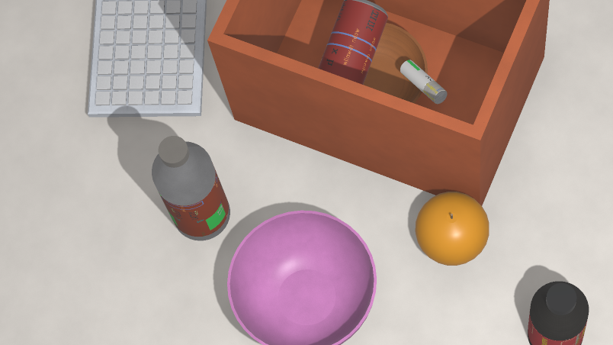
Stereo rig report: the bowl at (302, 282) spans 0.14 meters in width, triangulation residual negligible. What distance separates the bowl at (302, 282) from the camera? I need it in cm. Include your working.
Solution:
Physical span = 14.0 cm (given)
Opposite edges: (250, 335), (354, 230)
Span in pixels = sqrt((354 - 250)**2 + (335 - 230)**2) = 148 px
Focal length ~ 1760 px
Distance from the camera = focal length * physical span / span in pixels = 1760 * 14.0 / 148 = 166.5 cm
